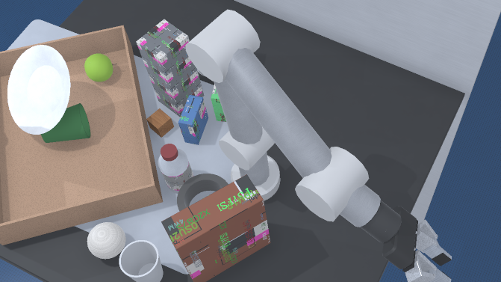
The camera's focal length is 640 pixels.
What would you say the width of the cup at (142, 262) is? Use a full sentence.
Width-wise, the cup at (142, 262) comes in at 8.3 cm.
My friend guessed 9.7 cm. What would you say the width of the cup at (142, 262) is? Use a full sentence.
The cup at (142, 262) measures 8.3 cm across.
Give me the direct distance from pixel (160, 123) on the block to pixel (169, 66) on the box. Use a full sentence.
In the real scene, pixel (160, 123) on the block and pixel (169, 66) on the box are separated by 14.5 cm, point to point.
